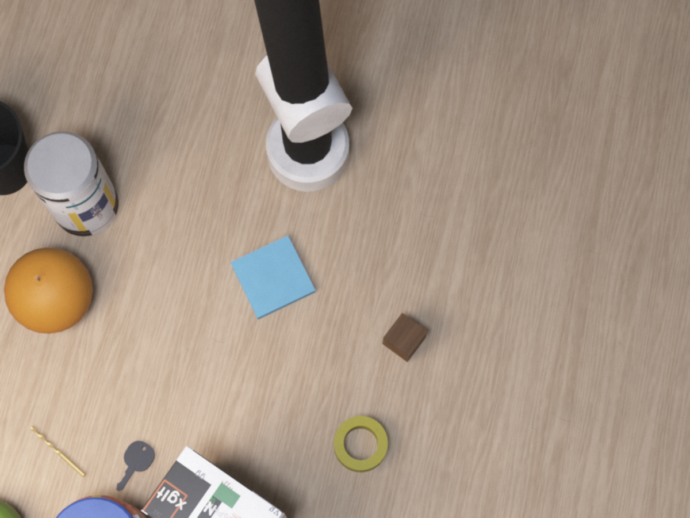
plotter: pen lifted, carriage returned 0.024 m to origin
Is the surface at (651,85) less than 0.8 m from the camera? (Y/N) N
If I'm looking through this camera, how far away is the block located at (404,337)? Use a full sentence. Measured from the camera, the block located at (404,337) is 1.157 m away.
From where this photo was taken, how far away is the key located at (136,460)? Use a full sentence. The depth of the key located at (136,460) is 1.151 m.
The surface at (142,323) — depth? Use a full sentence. The depth at the surface at (142,323) is 1.191 m.
